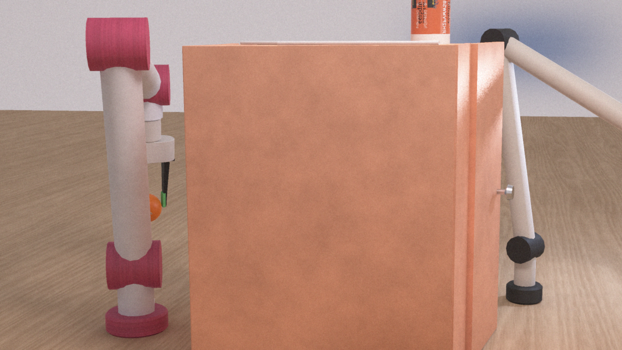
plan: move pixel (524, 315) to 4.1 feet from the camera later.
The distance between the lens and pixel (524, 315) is 5.7 feet.
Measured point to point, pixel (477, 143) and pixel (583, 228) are 3.9 feet apart.
